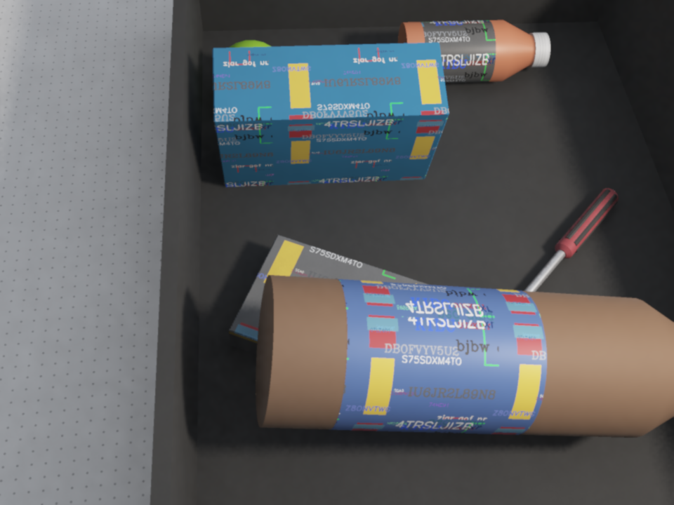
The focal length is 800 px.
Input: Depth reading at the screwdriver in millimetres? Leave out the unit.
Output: 611
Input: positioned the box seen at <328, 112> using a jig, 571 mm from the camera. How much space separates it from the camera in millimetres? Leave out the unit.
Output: 571
